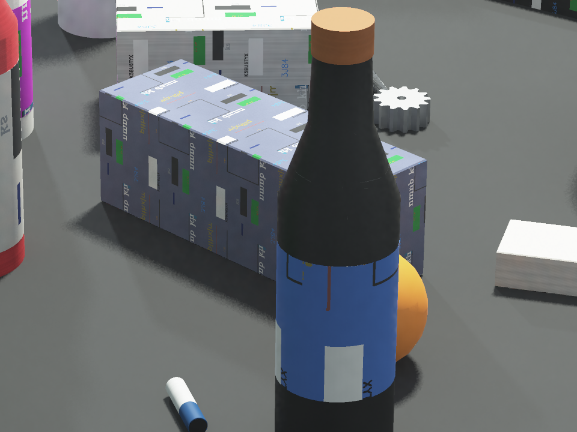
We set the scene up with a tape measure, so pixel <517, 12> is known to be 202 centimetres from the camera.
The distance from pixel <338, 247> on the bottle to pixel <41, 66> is 55 centimetres.
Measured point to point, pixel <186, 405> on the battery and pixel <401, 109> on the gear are 38 centimetres apart.
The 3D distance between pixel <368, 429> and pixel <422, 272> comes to 21 centimetres.
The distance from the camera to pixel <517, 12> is 202 centimetres.
